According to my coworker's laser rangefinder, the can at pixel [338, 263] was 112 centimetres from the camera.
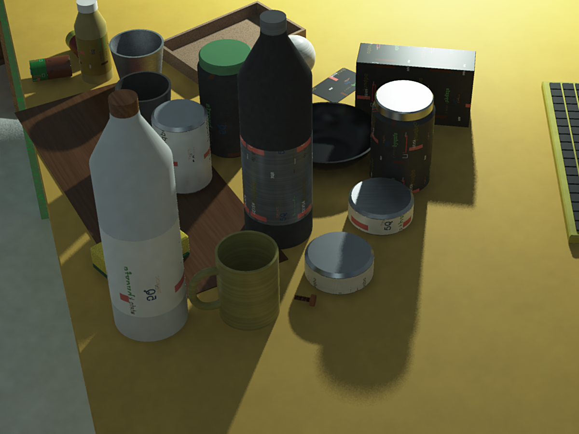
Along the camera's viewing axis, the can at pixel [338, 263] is 112 centimetres out.
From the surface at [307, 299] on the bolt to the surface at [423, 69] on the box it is 35 centimetres.
